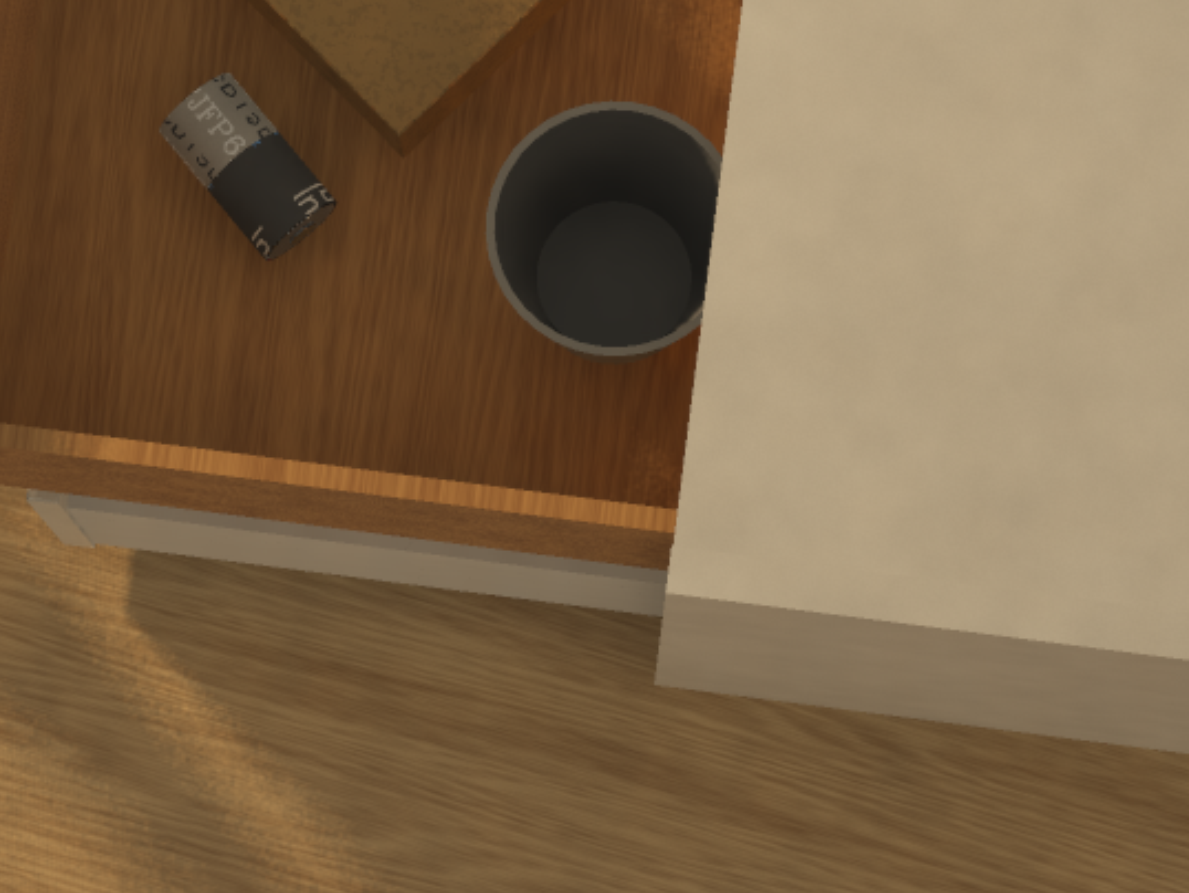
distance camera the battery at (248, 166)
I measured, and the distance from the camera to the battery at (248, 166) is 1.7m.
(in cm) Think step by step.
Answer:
Distance from the camera = 170.0 cm (from the question)
So the depth is 170.0 cm.
